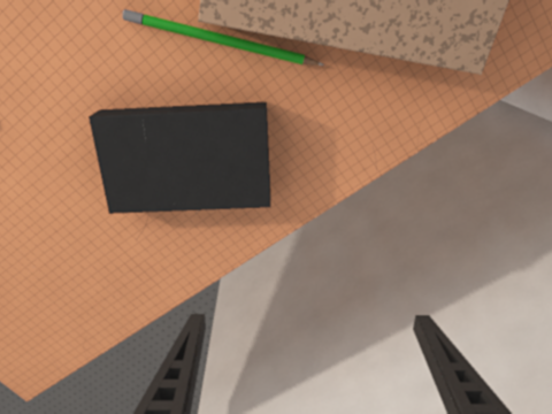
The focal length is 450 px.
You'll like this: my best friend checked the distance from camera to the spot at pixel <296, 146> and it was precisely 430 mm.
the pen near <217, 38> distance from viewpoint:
379 mm
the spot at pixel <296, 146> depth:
430 mm
